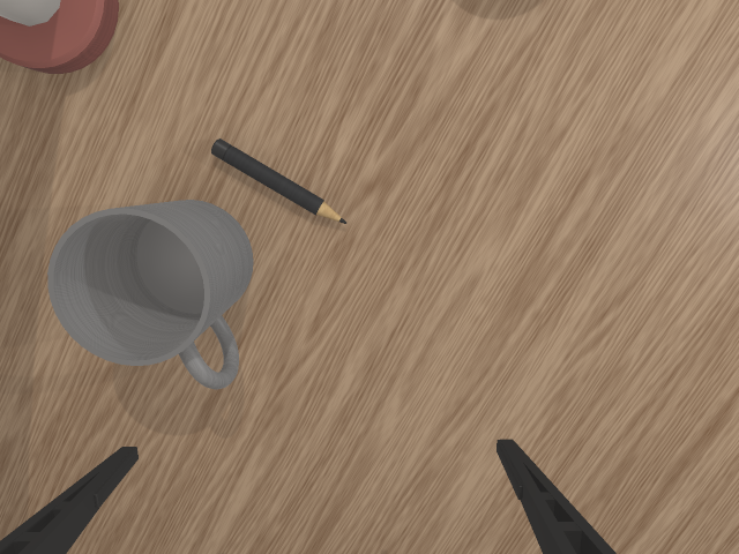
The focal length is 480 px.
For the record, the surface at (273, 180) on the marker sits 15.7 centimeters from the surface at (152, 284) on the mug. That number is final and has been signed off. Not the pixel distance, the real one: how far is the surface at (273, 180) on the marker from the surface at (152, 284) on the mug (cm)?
15.7 centimeters
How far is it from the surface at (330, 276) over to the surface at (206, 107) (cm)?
19.1 centimeters
